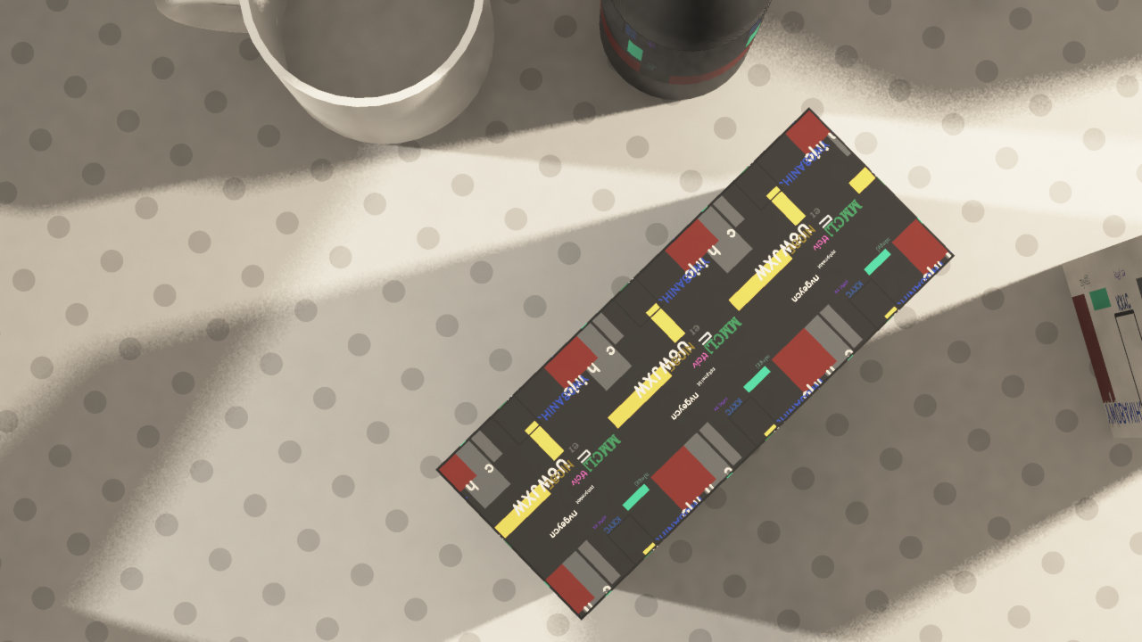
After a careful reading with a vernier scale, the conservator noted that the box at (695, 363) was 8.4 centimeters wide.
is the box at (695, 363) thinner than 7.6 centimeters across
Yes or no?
no

